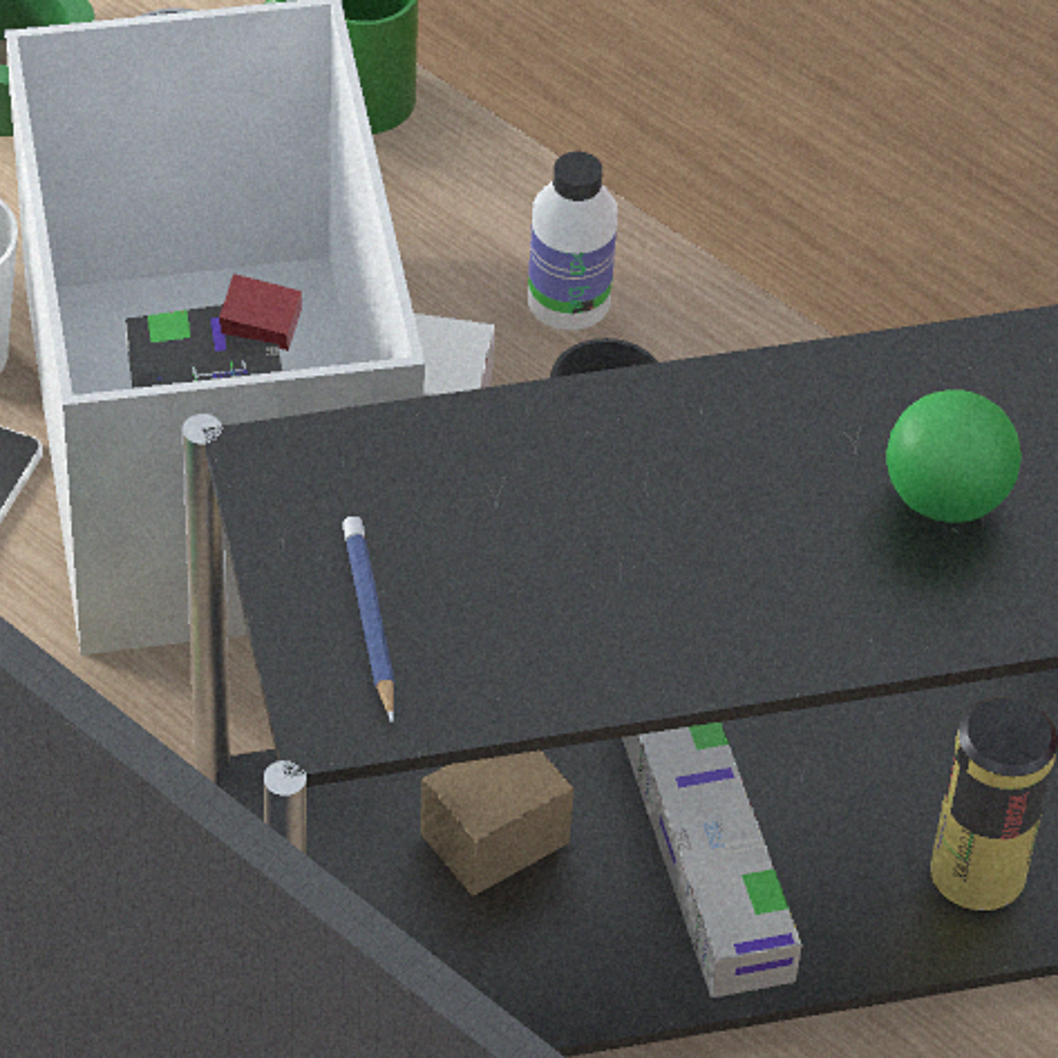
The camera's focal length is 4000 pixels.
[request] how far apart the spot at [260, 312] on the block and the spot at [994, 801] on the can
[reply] 0.5 m
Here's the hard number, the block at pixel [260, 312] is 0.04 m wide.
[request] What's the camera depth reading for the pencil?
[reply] 1.87 m
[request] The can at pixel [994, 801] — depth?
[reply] 2.02 m
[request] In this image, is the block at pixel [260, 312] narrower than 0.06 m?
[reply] yes
